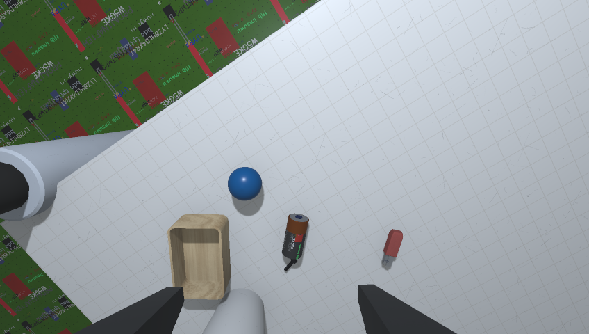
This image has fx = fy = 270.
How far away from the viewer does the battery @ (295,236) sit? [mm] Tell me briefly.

325 millimetres, roughly.

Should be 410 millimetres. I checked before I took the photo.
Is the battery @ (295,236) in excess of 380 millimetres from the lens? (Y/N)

Y

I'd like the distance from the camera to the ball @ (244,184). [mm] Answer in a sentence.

That's 375 millimetres.

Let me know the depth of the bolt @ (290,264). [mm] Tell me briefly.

448 millimetres from the camera.

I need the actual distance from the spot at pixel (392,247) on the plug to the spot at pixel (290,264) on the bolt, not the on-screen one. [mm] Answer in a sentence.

It comes to 168 millimetres.

